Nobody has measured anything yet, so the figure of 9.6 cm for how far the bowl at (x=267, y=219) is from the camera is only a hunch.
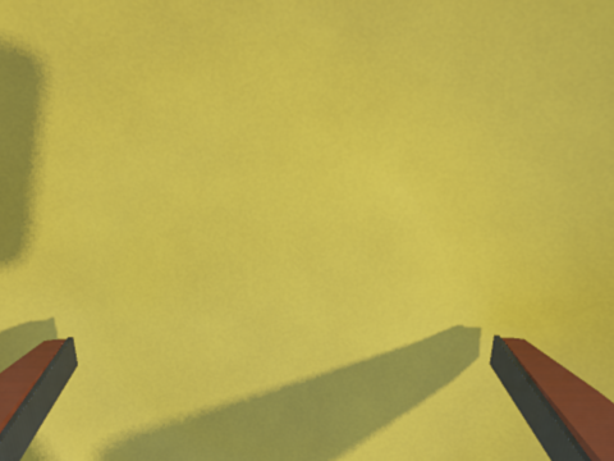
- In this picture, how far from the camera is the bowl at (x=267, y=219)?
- Around 11 cm.
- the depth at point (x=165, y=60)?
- Around 9.9 cm.
